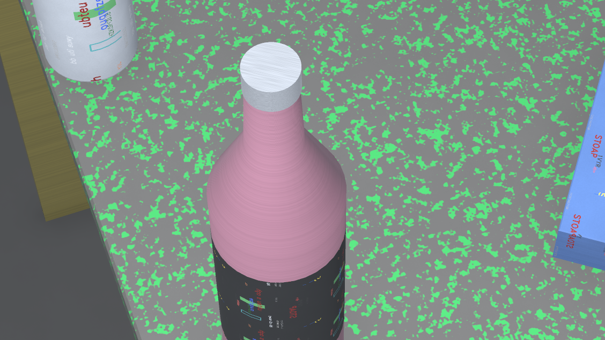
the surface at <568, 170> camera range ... 117 cm
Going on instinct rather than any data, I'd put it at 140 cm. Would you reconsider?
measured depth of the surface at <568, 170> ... 117 cm
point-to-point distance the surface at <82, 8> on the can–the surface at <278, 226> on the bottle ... 29 cm
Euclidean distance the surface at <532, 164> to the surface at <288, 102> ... 36 cm
